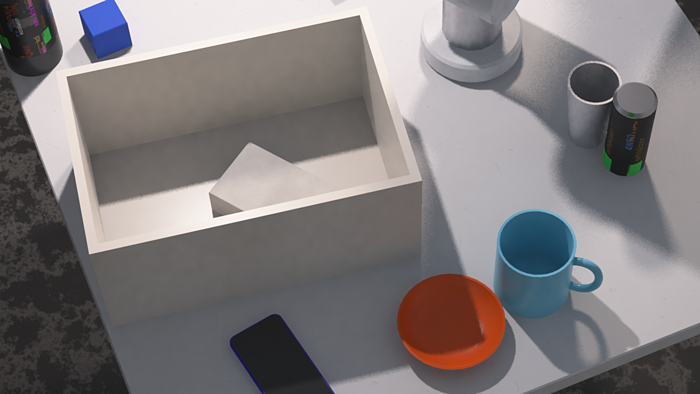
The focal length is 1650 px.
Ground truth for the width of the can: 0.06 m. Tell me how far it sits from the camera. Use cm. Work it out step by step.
Actual span ≈ 6.0 cm, as given
Opposite edges: (608, 124), (651, 133)
Apparent span = √((651 - 608)² + (133 - 124)²) = 44 px
Depth = focal length · actual span / apparent span = 1650 · 6.0 / 44 = 225.0 cm
